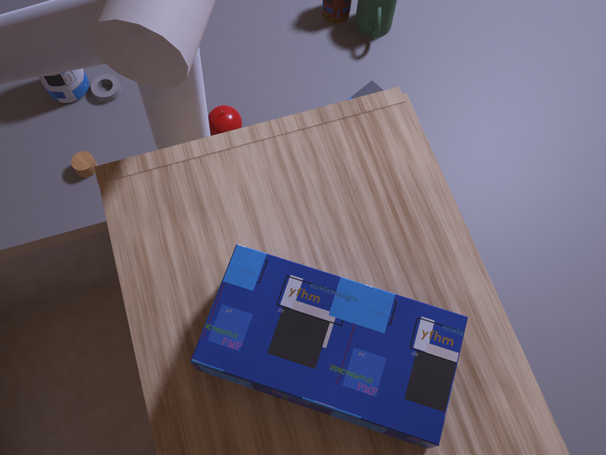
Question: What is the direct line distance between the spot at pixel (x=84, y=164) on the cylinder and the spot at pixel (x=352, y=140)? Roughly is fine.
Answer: 83 cm

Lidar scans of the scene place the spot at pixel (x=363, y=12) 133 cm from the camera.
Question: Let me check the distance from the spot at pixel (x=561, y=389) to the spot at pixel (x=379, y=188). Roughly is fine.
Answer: 81 cm

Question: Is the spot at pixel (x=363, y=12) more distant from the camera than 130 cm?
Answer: yep

